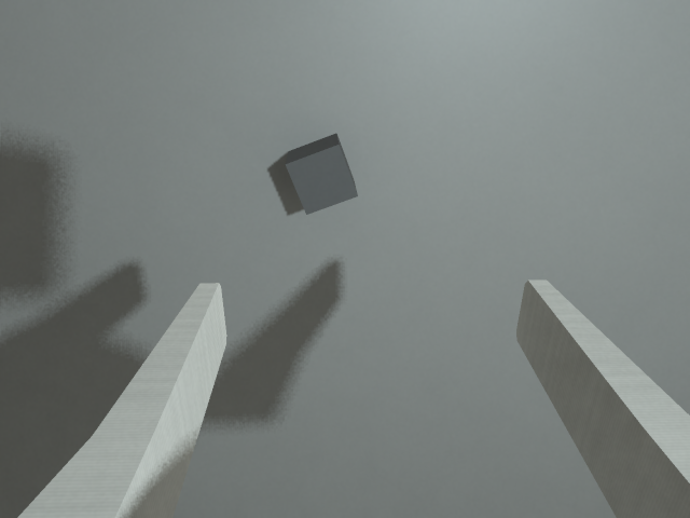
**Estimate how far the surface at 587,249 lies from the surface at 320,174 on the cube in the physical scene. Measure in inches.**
I'd say 5.6 inches.

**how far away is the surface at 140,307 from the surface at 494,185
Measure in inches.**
Approximately 7.2 inches.

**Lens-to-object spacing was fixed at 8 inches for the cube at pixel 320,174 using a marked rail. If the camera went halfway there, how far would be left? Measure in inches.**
That comes to 4 inches.

